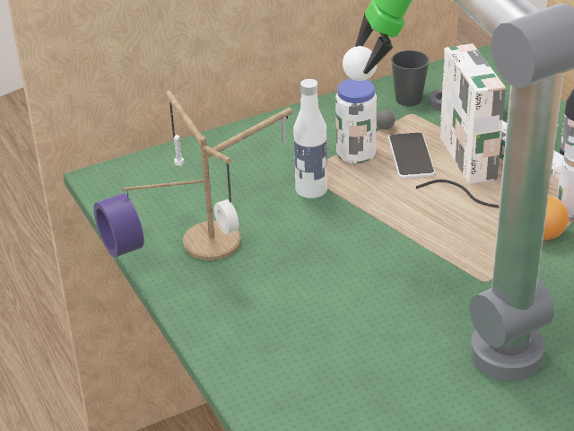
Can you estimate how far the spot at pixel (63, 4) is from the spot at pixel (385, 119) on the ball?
0.67 metres
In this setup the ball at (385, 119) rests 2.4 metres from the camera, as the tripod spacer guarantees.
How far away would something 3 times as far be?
7.2 metres
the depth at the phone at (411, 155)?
2.34 metres
